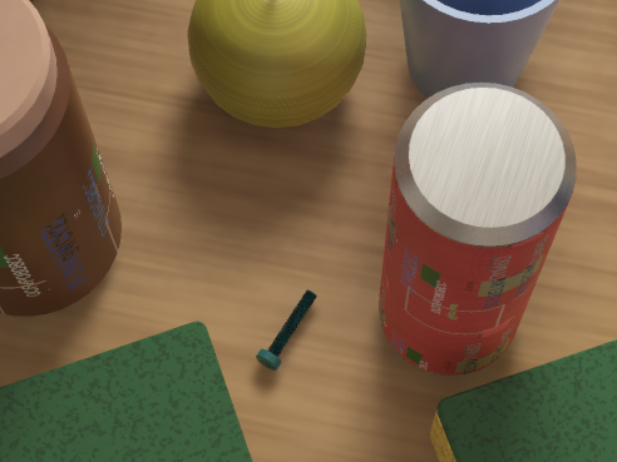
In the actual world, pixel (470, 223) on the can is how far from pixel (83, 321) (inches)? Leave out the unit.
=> 7.5
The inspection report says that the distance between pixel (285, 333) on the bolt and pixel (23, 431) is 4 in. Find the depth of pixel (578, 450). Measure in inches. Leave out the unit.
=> 17.3
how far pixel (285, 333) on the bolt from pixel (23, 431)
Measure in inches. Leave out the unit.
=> 4
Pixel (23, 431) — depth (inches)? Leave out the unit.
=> 17.6
